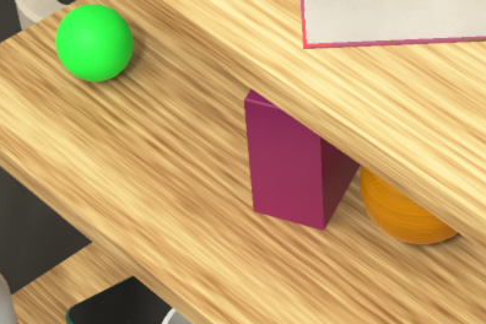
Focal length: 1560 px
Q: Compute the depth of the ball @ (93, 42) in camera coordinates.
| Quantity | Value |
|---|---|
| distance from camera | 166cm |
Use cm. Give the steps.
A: Distance = 166.0 cm (from the question)
So the depth is 166.0 cm.
